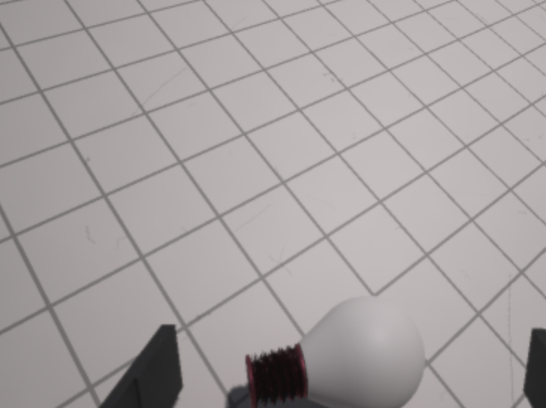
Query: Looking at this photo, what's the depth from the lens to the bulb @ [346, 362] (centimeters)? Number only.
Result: 12.4
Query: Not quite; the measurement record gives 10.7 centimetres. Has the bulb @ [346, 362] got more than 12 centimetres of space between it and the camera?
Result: No.
